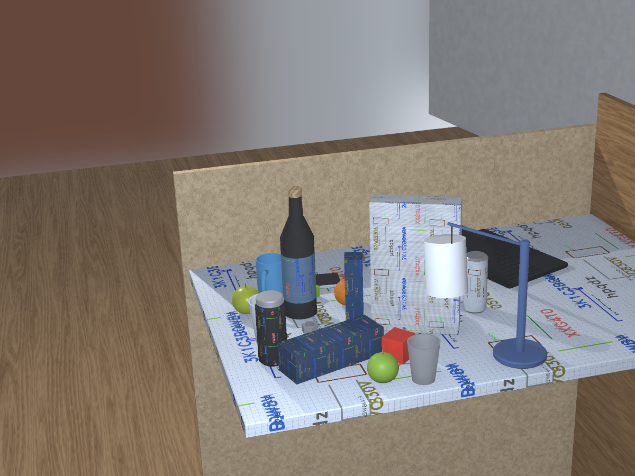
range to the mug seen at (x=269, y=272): 227 cm
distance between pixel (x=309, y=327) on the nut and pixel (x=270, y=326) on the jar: 18 cm
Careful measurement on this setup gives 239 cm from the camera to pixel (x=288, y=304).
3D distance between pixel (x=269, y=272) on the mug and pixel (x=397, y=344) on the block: 44 cm
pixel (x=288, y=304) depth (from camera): 239 cm
